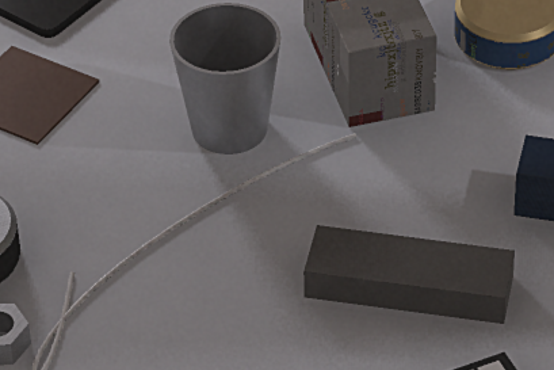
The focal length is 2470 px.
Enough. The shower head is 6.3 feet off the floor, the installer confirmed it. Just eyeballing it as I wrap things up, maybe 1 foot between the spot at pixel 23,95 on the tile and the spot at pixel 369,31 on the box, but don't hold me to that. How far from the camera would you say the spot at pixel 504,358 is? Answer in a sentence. It's about 5.4 feet away.
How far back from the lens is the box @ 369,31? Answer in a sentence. The depth is 6 feet.
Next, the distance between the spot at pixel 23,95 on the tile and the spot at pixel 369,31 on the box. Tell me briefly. Estimated: 0.9 feet.
